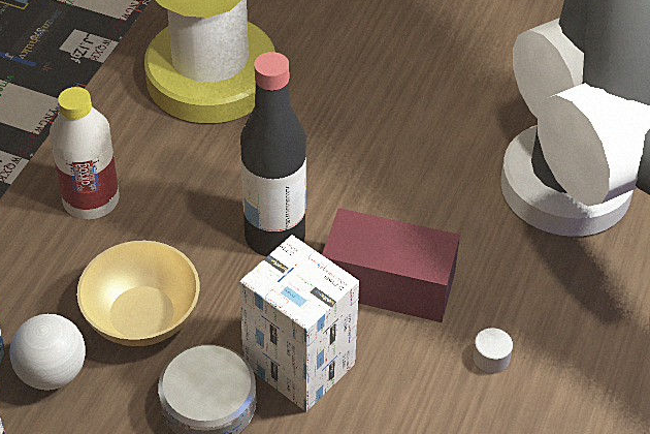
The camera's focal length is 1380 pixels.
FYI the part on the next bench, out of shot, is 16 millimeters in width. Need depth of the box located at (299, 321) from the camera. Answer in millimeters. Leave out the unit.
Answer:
1132
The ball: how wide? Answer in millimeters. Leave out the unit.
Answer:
65
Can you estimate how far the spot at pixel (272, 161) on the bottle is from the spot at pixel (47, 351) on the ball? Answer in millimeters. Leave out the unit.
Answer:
259
